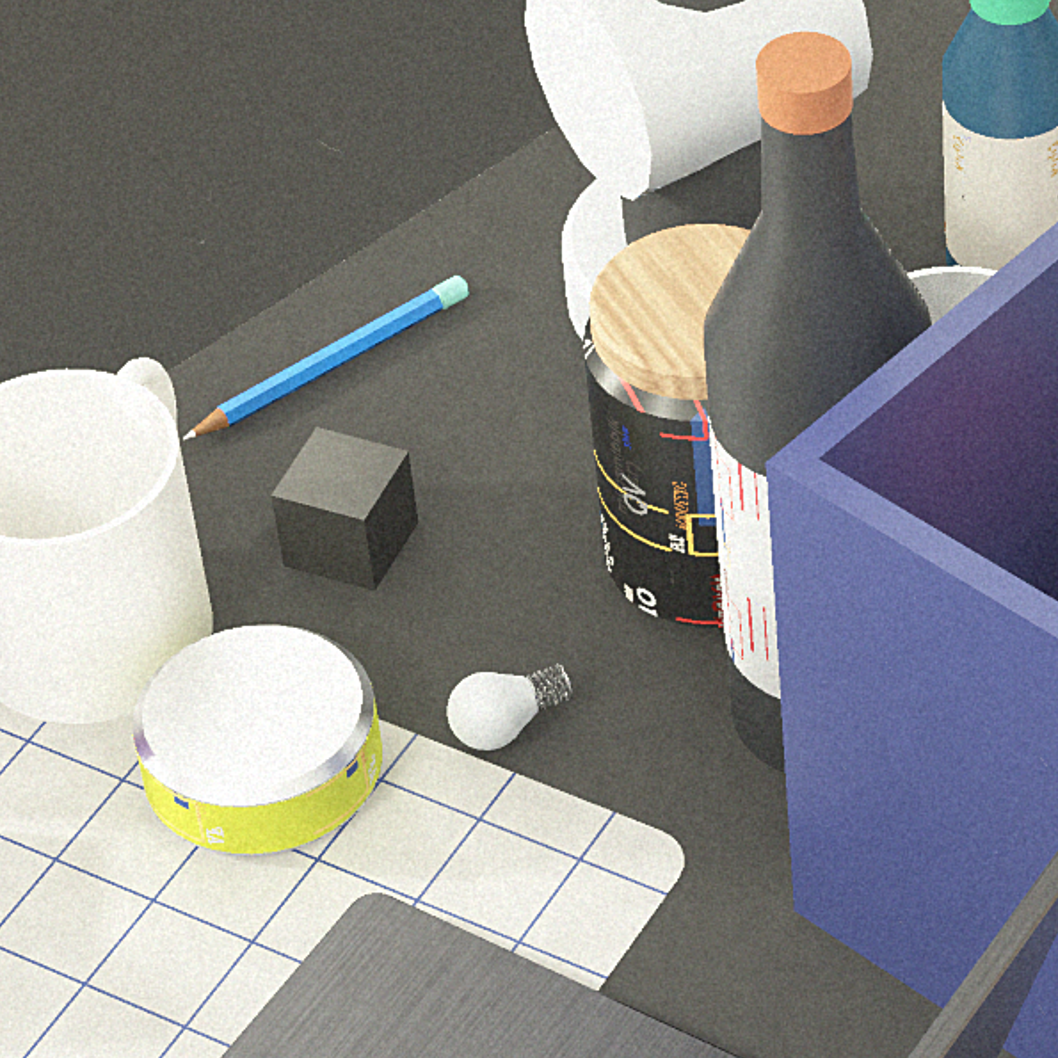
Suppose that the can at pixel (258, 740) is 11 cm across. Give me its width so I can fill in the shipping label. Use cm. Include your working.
Real size = 11.0 cm, as given
Answer: 11.0 cm
